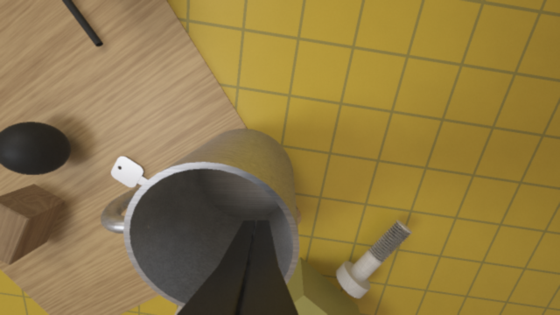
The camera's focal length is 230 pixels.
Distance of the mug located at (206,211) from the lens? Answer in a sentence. I'd say 201 millimeters.
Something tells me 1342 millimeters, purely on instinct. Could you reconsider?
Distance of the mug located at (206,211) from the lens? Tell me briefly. Roughly 201 millimeters.
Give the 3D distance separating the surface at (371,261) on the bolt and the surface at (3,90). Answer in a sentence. My estimate is 351 millimeters.
